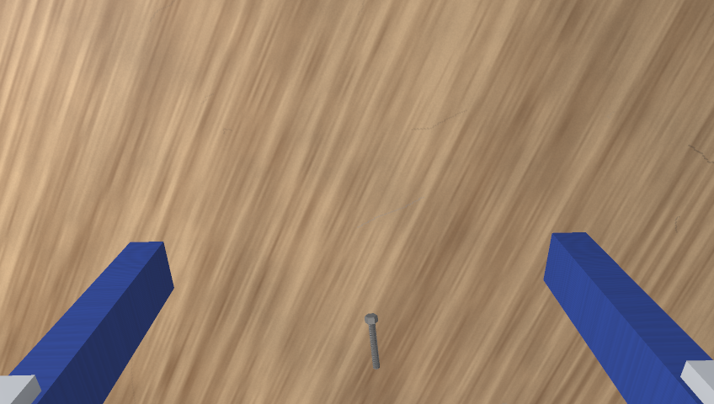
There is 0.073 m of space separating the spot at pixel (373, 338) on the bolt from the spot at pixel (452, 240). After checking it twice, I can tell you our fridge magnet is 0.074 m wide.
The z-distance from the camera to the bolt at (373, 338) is 0.258 m.
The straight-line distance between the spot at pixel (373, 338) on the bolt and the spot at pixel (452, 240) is 0.073 m.
